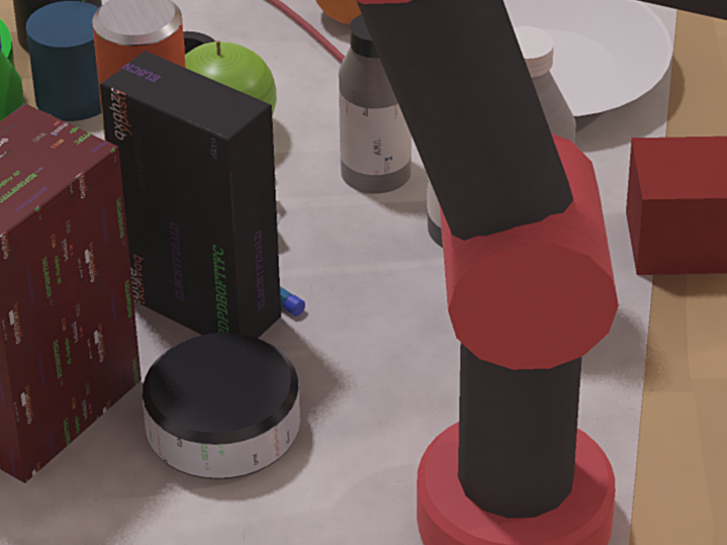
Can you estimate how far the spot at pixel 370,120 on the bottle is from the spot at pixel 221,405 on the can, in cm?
23.6
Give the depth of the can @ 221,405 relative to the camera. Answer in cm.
118.4
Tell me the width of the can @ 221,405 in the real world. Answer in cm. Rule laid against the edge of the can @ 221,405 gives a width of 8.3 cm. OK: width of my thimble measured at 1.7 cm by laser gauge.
8.3
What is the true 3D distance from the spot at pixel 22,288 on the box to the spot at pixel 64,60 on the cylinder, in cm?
31.7
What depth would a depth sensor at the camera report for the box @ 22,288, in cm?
112.4
